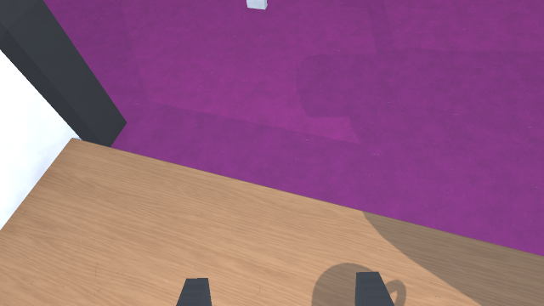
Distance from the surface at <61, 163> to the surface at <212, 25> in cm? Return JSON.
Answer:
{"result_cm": 158.9}
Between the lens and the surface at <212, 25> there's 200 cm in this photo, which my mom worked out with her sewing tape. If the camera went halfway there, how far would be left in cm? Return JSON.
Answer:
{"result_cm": 100}
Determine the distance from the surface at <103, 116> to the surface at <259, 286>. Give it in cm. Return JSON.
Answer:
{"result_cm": 128.3}
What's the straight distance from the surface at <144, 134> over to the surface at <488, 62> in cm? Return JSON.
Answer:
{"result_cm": 158.4}
